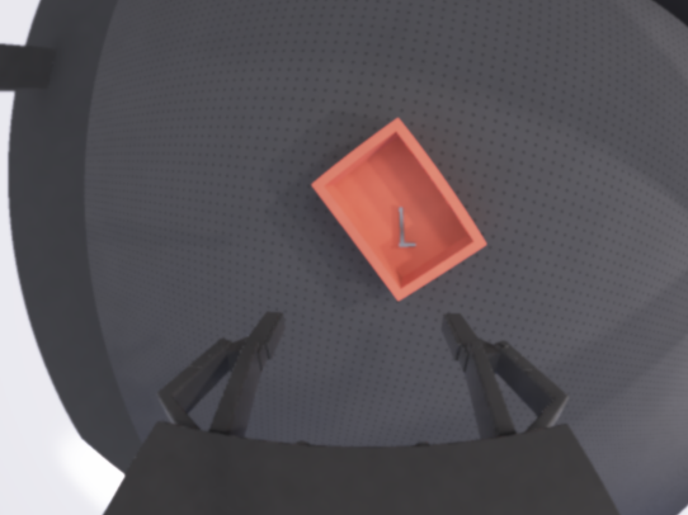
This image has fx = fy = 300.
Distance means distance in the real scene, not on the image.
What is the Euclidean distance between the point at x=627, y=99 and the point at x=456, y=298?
Around 27.6 cm.
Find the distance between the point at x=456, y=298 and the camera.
Around 26.6 cm.
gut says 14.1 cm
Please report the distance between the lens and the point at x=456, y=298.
Around 26.6 cm.
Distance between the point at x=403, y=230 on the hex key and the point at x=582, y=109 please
Around 20.9 cm.
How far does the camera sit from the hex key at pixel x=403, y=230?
Around 25.5 cm.
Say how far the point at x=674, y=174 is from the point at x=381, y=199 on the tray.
Around 32.7 cm.
